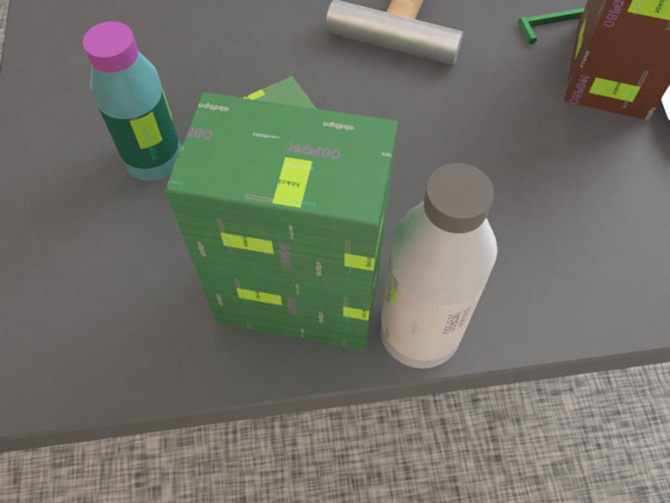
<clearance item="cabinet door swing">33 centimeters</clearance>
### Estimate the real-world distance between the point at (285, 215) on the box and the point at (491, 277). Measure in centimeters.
Approximately 20.5 centimeters

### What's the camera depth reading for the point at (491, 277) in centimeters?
Approximately 46.5 centimeters

